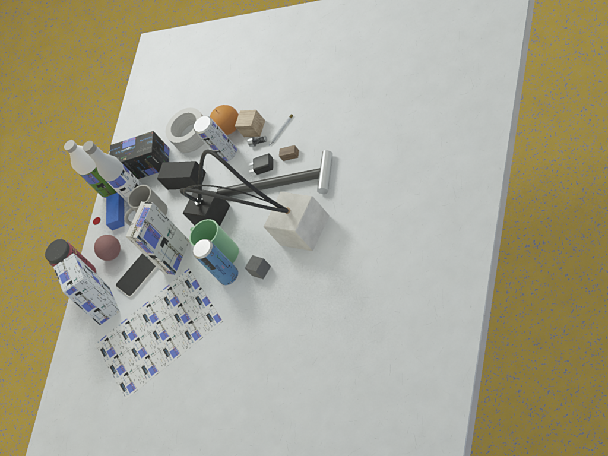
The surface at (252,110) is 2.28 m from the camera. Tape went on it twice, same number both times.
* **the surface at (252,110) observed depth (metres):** 2.28
